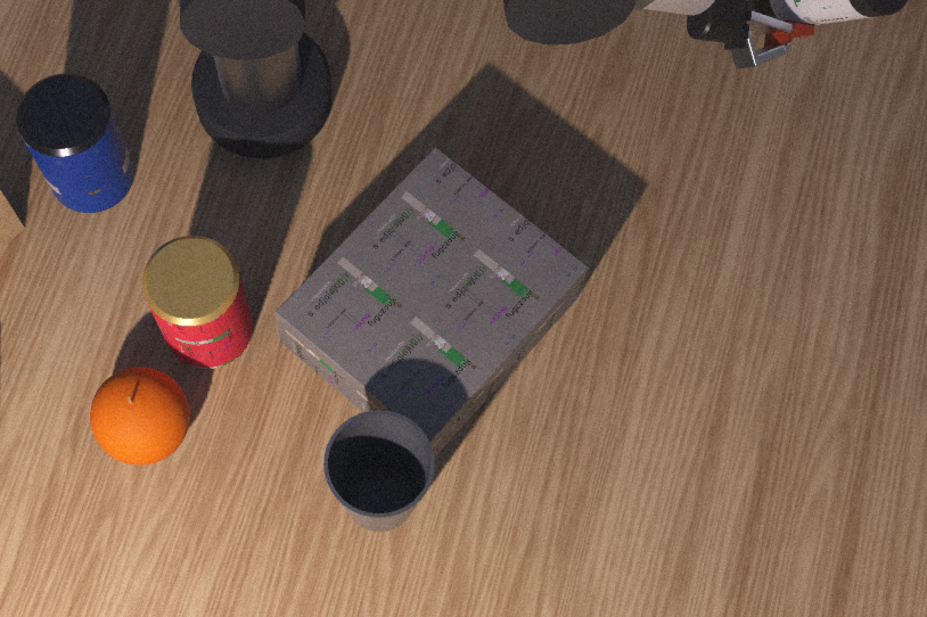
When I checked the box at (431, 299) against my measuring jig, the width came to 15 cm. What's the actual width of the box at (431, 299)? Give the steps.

True span ≈ 15.0 cm (as stated)
No estimate is needed, so the answer is 15.0 cm.
